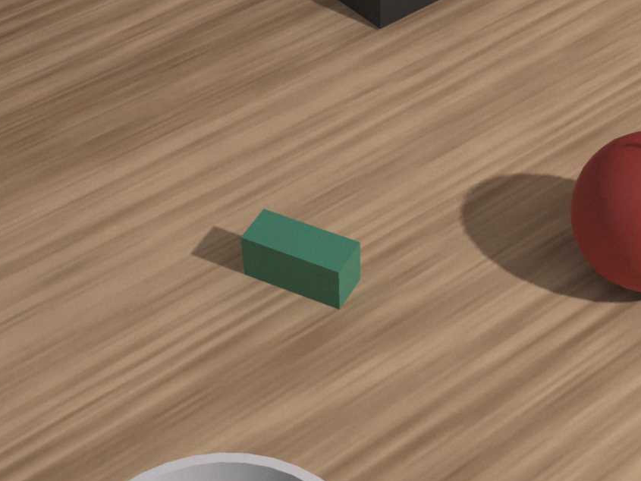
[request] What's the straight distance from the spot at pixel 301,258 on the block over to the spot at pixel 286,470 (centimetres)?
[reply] 14.5
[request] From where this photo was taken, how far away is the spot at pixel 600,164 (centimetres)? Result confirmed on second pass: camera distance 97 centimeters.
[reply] 97
